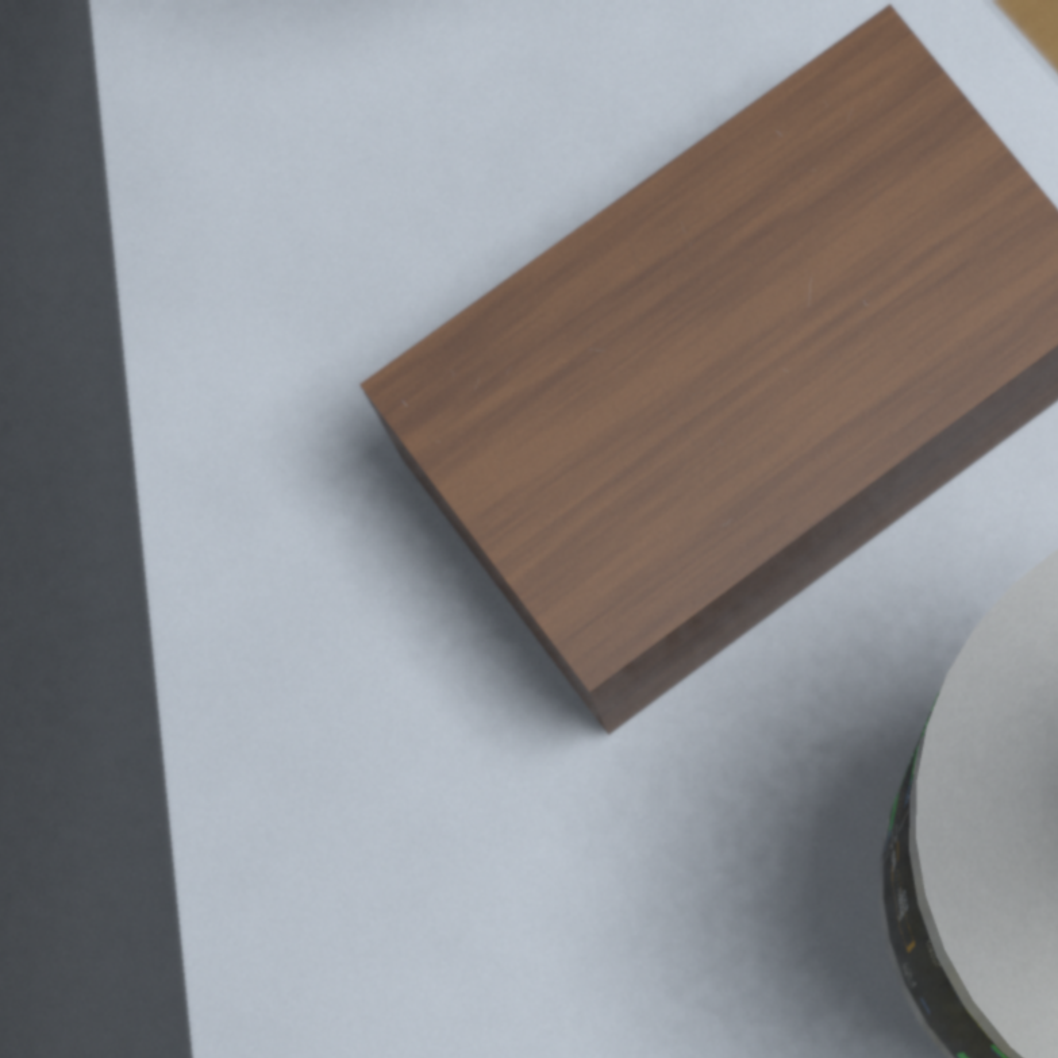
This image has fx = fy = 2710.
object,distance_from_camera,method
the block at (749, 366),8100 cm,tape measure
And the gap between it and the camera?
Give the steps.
8100 cm can't be right, so I'll go by the picture.
Actual size: about 9.0 cm
Edge pixels: (480, 562), (1019, 161)
Size in pixels = sqrt((1019 - 480)^2 + (562 - 161)^2) = 672 px
Distance from the camera = focal length * actual size / size in pixels = 2710 * 9.0 / 672 = 36.3 cm
